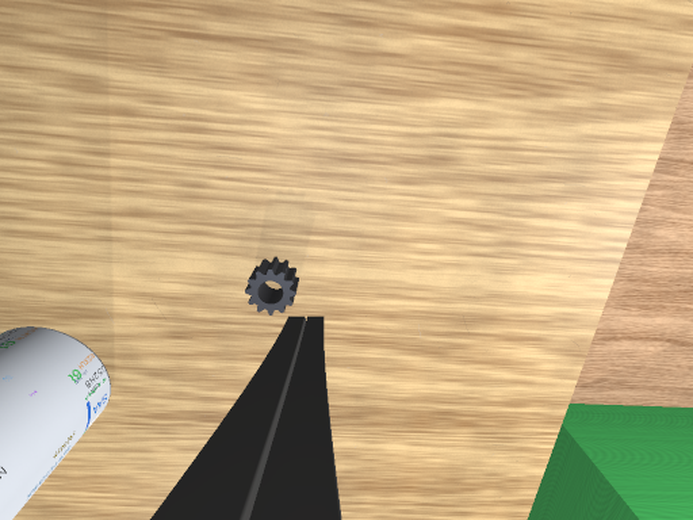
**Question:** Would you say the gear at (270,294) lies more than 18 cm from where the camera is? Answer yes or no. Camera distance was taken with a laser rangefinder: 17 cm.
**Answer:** no

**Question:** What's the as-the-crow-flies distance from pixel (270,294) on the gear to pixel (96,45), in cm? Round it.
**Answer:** The segment joining pixel (270,294) on the gear and pixel (96,45) has a length of 12 cm.

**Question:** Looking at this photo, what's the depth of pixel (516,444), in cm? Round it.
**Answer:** Measured from the camera, pixel (516,444) is 22 cm away.

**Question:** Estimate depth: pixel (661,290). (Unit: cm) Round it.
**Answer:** Relative to the camera, pixel (661,290) sits at a depth of 82 cm.

